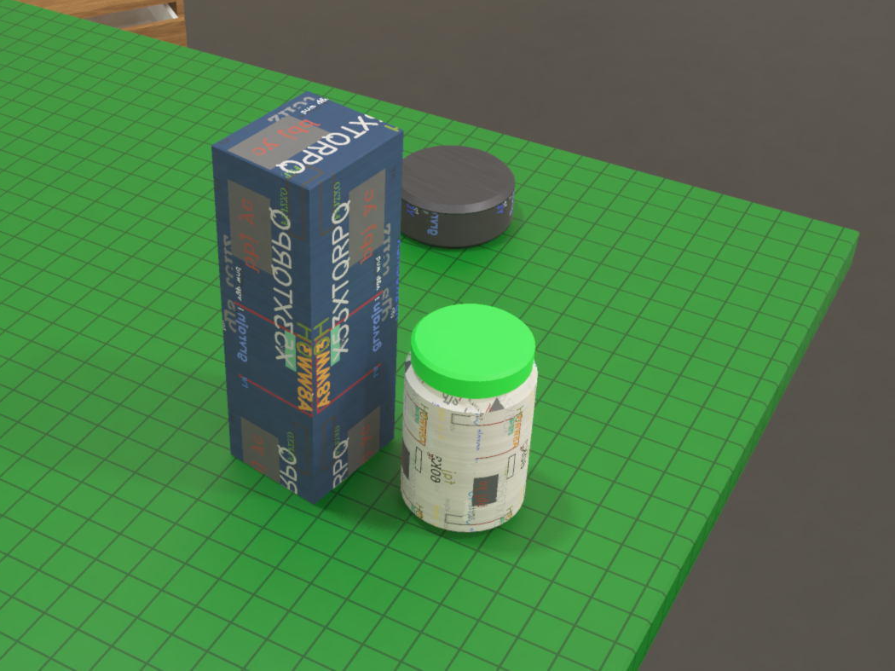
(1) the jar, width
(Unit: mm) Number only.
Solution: 65
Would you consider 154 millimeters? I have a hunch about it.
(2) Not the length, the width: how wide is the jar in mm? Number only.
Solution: 65
